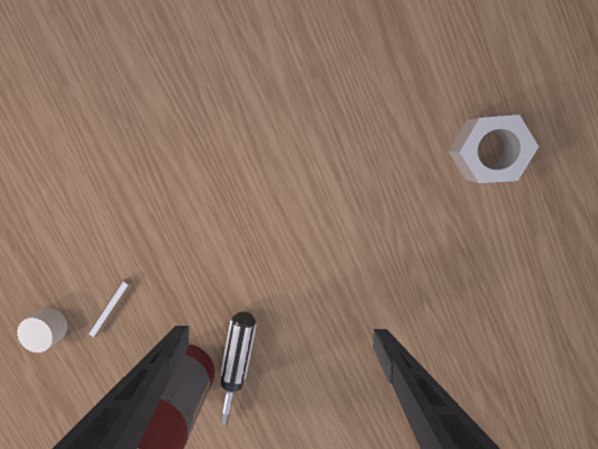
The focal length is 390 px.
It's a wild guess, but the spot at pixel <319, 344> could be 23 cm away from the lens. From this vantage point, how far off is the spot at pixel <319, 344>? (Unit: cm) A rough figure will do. roughly 29 cm
